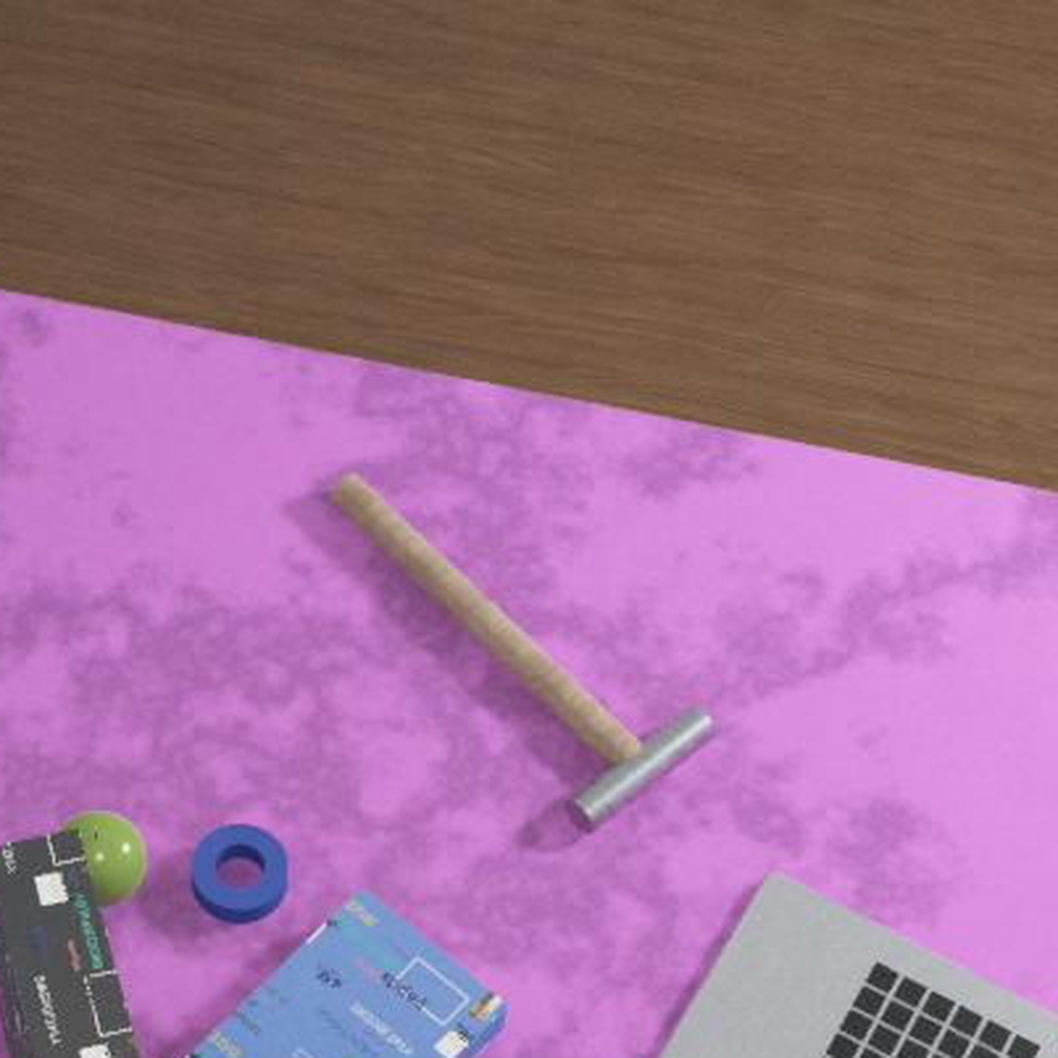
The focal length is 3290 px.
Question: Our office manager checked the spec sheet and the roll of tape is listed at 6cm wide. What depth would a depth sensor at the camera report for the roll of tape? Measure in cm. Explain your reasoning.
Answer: True size ≈ 6.0 cm, as given
Opposite edges: (193, 873), (288, 873)
Apparent size = 288 − 193 = 95 px
Distance from the camera = focal length × true size / apparent size = 3290 × 6.0 / 95 = 207.8 cm
